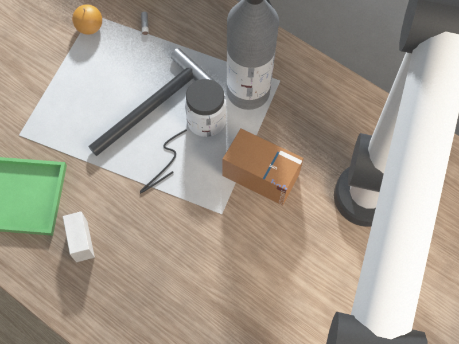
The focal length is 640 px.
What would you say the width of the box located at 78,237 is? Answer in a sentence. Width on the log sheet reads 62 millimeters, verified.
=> The span of the box located at 78,237 from edge to edge is 62 millimeters.
